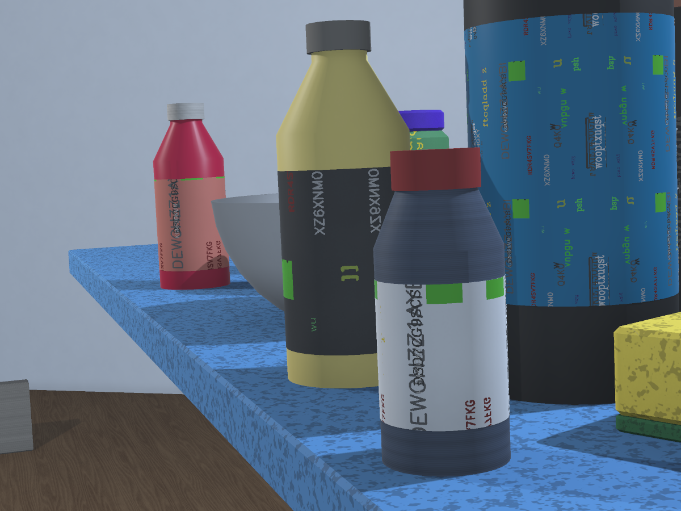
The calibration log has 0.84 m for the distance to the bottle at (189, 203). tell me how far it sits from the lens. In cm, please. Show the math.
Depth = 84.0 cm, as given
Answer: 84.0 cm
